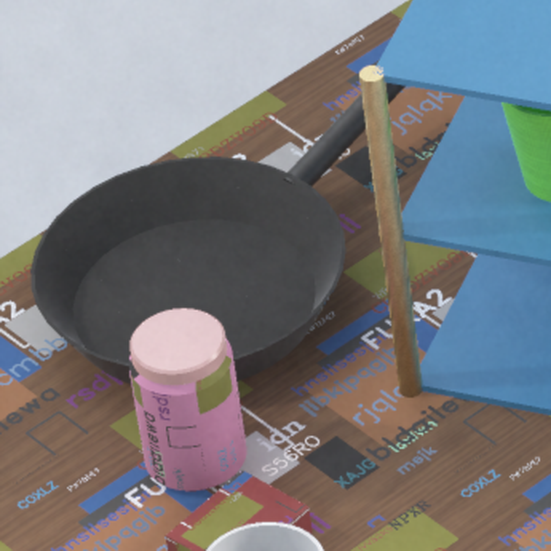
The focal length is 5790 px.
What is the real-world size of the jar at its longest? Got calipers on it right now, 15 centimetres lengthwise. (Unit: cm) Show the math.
True span = 15.0 cm (given)
So the length is 15.0 cm.
